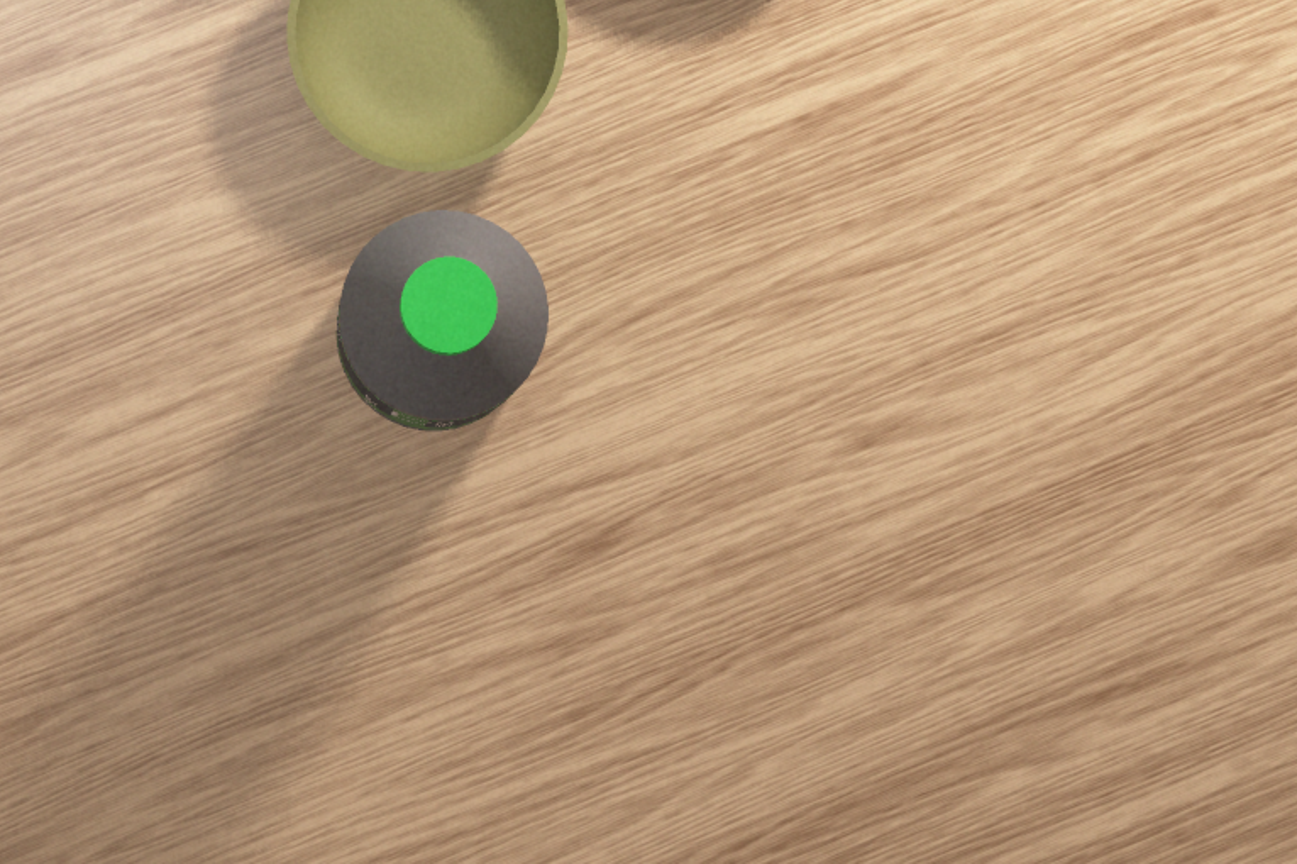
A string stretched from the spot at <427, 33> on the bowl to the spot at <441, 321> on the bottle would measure 17.2 cm.
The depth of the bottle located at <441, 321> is 120 cm.
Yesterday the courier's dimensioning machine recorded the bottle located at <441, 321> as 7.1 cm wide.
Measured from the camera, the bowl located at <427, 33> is 135.1 cm away.
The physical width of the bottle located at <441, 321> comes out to 7.1 cm.
